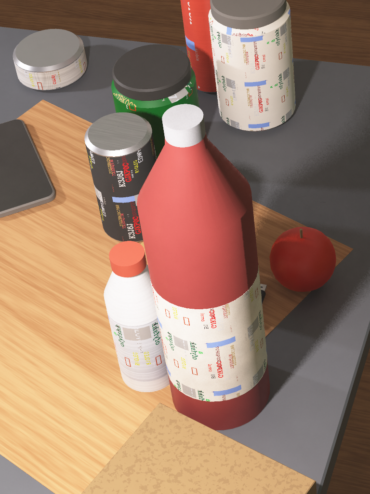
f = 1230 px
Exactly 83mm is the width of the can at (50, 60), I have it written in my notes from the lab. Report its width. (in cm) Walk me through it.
True size ≈ 8.3 cm (as stated)
Answer: 8.3 cm
